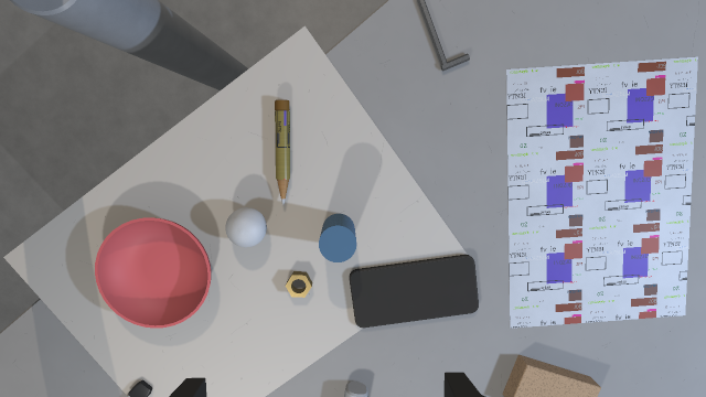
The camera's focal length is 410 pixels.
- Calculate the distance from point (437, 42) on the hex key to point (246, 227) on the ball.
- 27.8 centimetres
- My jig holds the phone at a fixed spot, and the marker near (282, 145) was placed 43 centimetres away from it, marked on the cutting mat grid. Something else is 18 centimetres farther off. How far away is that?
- 61 centimetres
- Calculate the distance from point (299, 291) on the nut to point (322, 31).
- 98.9 centimetres
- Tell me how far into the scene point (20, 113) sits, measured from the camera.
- 125.1 centimetres
